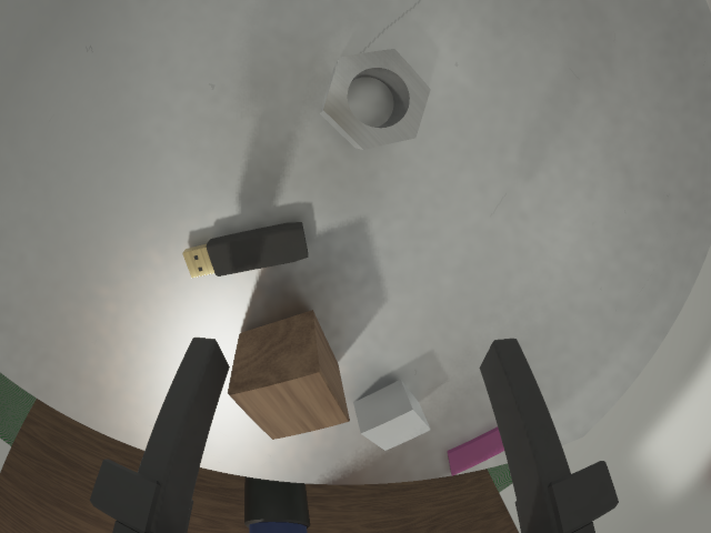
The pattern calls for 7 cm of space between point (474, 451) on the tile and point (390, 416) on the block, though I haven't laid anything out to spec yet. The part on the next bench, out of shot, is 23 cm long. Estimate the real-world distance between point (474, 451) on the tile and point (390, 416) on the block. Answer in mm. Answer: 196
